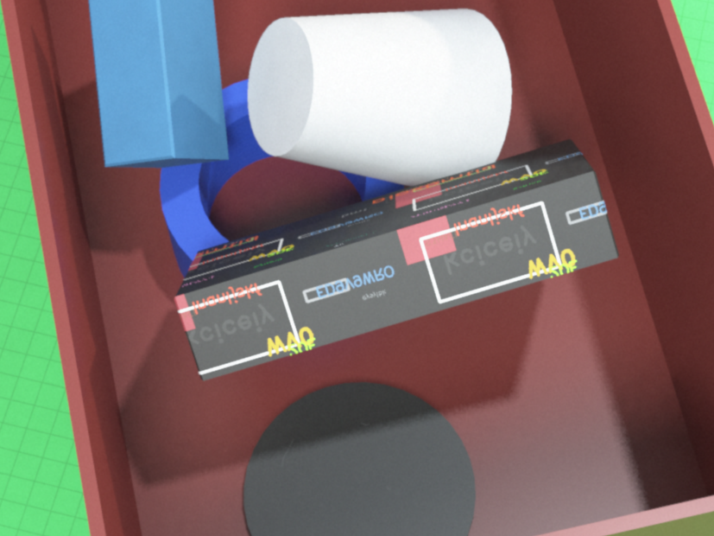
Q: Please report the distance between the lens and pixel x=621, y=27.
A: 790 mm
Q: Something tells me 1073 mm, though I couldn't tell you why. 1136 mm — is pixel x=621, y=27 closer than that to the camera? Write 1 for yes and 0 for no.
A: 1
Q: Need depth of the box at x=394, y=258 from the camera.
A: 700 mm
